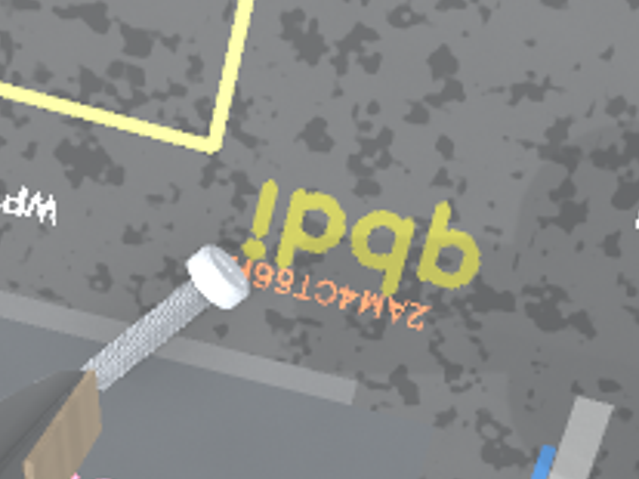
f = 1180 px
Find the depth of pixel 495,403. 22.2 cm.
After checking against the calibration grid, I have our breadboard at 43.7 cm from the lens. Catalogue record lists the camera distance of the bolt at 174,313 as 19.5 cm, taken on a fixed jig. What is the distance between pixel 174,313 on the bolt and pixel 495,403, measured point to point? 5.7 cm.
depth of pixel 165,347 20.5 cm.
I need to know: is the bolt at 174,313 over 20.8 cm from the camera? No.
